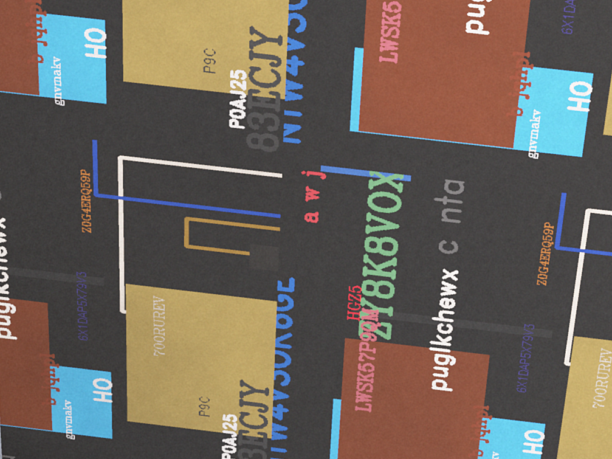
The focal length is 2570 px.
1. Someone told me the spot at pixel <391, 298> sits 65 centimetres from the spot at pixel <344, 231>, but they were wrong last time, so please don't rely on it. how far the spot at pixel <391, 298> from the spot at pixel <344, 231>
2.8 centimetres
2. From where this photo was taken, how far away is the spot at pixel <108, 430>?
80 centimetres
